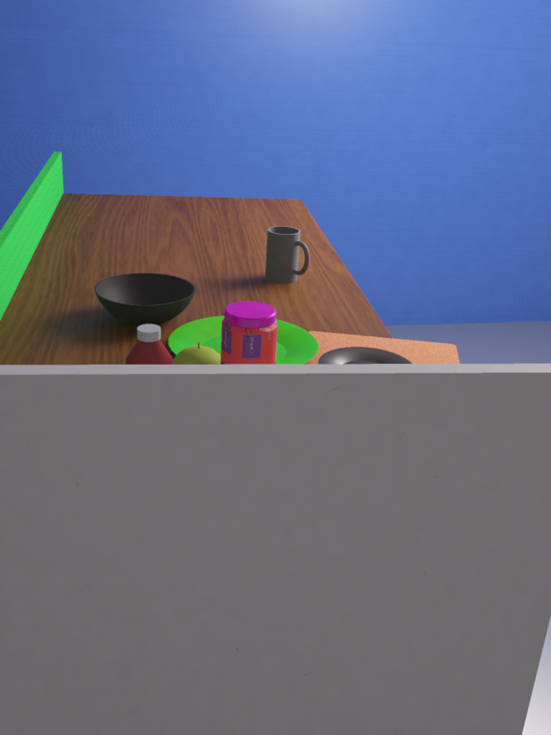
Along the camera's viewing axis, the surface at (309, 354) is 1326 mm out.
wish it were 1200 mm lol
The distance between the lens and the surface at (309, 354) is 1326 mm.
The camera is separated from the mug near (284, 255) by 1679 mm.
